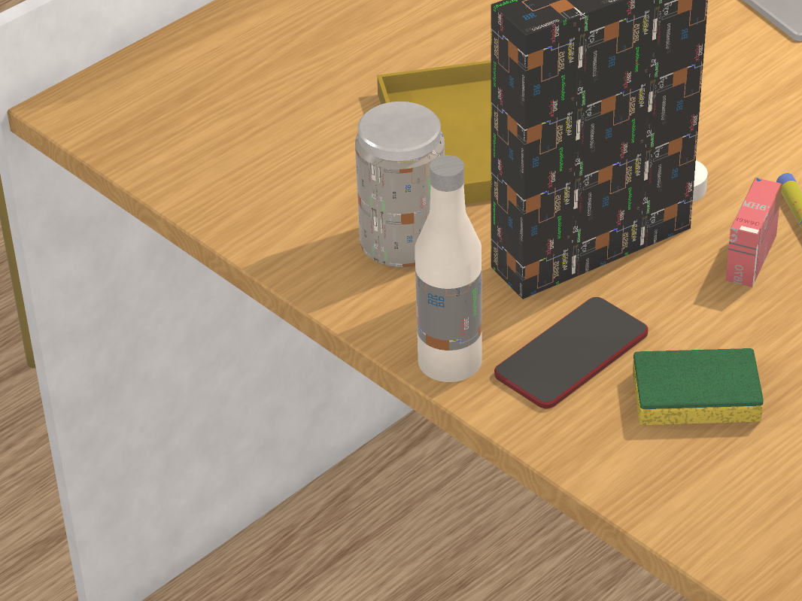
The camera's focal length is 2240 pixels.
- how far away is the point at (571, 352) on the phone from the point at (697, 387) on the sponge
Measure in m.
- About 0.13 metres.
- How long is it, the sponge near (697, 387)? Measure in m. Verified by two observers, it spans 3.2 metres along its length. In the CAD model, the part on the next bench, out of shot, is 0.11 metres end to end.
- Roughly 0.11 metres. The 3.2 metres figure must have the wrong number or unit.
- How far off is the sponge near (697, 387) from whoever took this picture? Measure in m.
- About 2.03 metres.
